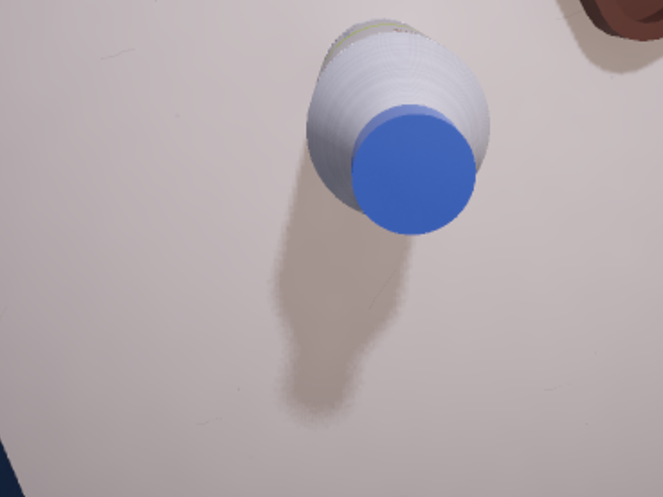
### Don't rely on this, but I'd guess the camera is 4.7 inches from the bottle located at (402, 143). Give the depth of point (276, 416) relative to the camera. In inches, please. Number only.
14.5

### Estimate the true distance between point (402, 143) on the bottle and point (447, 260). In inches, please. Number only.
7.6

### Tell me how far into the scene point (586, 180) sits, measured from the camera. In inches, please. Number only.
12.1

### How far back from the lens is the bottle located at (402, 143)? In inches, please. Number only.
5.6

